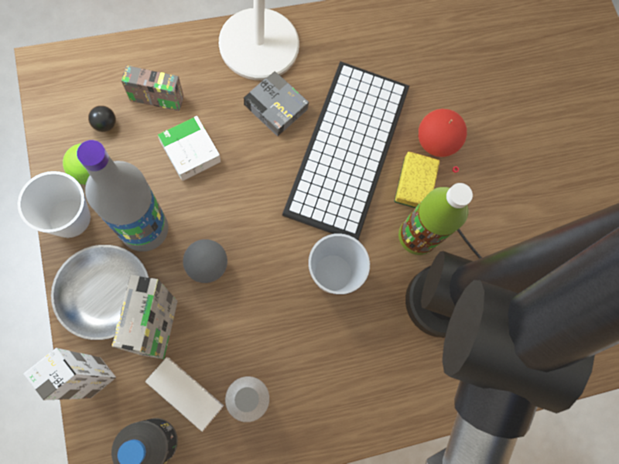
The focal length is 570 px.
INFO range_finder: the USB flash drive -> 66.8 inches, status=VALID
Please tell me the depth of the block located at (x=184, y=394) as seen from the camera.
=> about 32.3 inches
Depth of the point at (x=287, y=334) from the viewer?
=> about 34.8 inches
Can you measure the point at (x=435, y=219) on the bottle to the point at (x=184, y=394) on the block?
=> about 17 inches
